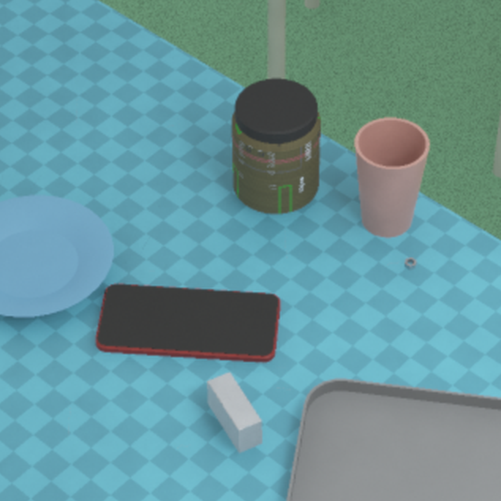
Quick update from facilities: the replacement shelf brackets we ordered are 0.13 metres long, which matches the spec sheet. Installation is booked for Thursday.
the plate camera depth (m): 1.57
